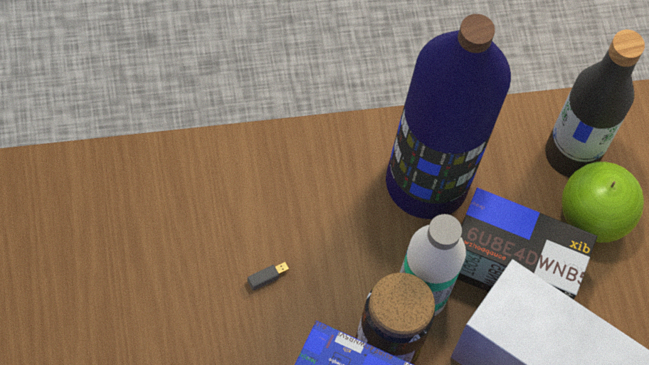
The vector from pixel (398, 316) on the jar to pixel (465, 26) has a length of 0.3 m.
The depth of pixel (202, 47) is 2.3 m.
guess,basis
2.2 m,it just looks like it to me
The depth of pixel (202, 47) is 2.3 m.
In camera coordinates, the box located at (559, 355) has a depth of 1.4 m.
